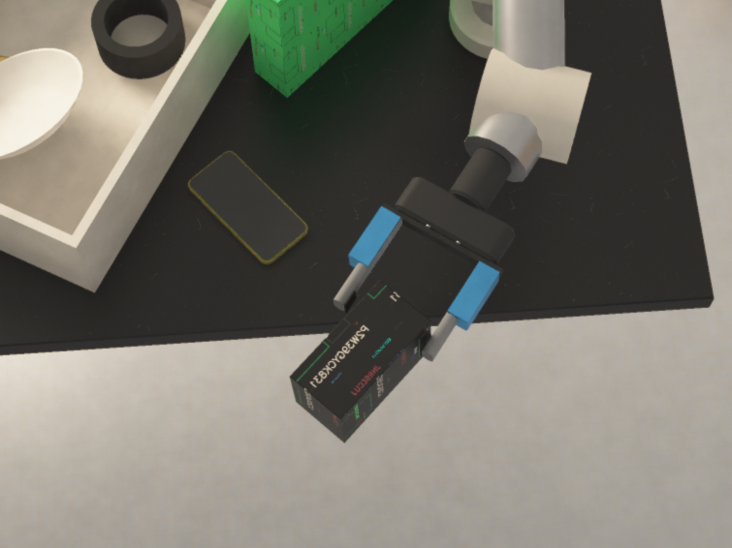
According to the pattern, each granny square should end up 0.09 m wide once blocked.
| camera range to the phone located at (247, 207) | 1.7 m |
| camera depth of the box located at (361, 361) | 1.4 m |
